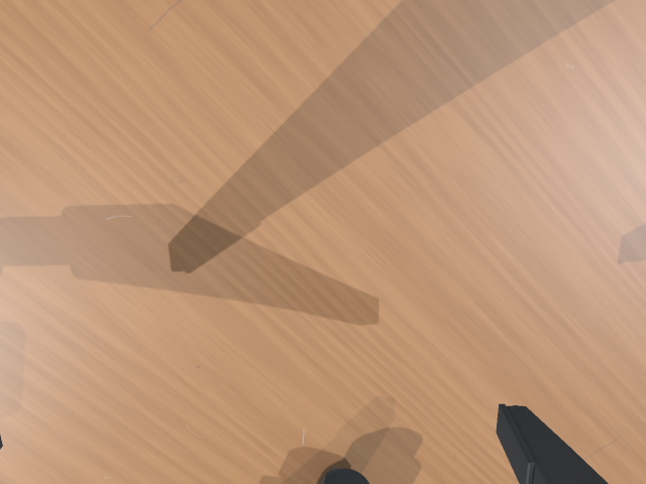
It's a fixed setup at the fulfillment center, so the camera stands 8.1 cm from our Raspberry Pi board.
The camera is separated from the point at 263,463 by 18 cm.
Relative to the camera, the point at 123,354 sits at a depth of 17 cm.
